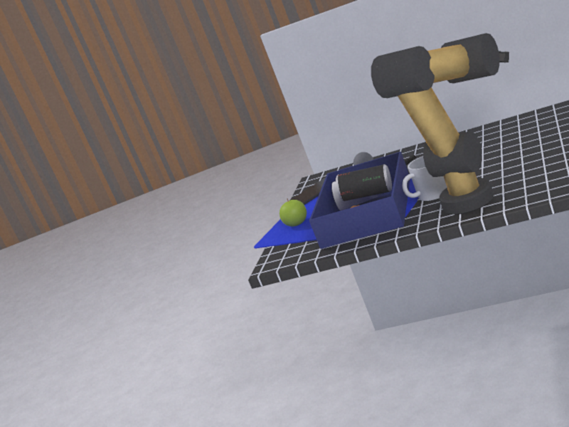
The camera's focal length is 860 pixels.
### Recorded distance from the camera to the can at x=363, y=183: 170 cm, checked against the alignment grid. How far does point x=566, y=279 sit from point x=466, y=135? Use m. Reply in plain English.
The vector from point x=466, y=135 to point x=566, y=279 has a length of 0.89 m.

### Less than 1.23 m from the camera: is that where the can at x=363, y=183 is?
No

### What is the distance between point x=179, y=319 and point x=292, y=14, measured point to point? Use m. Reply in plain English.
A straight line from point x=179, y=319 to point x=292, y=14 would be 2.18 m long.

